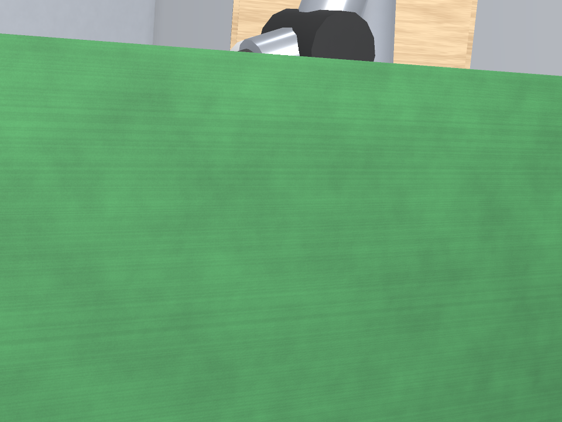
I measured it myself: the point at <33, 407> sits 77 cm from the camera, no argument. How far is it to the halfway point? It works out to 38.5 cm.
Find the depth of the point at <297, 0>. 177.3 cm from the camera.
